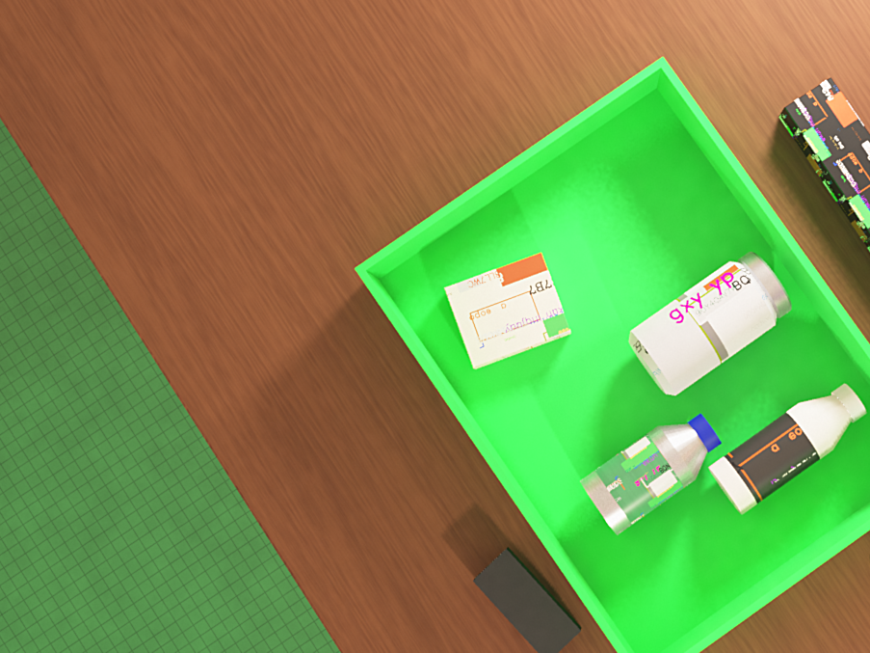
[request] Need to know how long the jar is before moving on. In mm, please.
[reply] I'd say 127mm.
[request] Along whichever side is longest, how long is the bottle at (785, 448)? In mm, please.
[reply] It comes to about 132mm.
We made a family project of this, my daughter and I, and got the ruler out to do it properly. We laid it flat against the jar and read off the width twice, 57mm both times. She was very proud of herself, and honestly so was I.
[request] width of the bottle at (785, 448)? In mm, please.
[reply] 41mm wide.
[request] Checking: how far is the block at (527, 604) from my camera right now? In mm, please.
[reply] That's 1084mm.
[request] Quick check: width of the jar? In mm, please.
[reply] According to the information above, 57mm.
